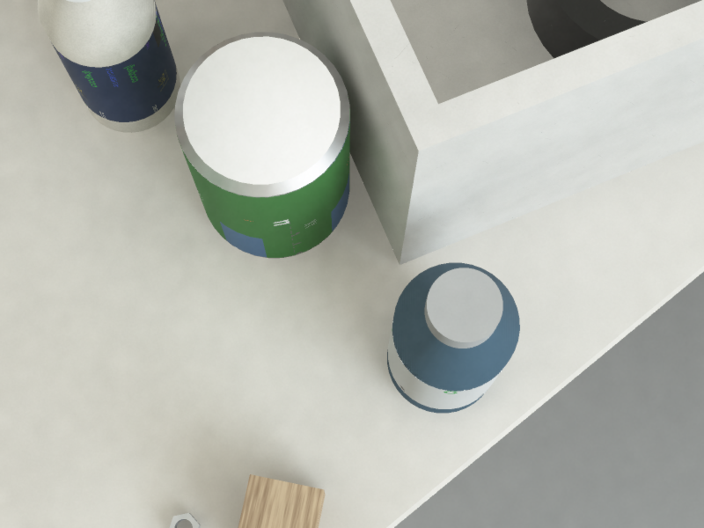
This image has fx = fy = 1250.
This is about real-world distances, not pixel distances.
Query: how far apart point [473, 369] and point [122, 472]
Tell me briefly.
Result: Around 187mm.
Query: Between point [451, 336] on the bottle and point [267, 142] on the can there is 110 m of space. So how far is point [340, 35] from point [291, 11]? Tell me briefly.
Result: Somewhere around 123mm.
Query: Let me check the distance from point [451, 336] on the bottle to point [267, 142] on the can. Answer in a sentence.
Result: I think there's been a mix-up: it looks like 113mm, not 110 m.
